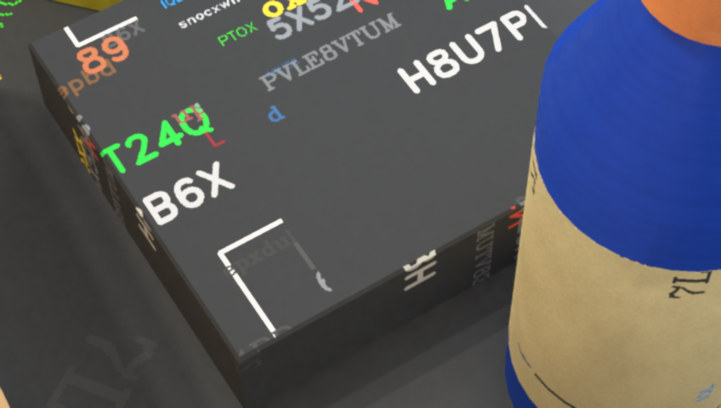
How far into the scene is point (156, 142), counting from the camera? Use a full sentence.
The distance from the camera to point (156, 142) is 15.7 inches.

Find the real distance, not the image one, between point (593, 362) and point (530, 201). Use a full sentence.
The direct distance between point (593, 362) and point (530, 201) works out to 1.5 inches.

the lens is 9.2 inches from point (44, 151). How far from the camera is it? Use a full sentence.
The depth of point (44, 151) is 9.2 inches.

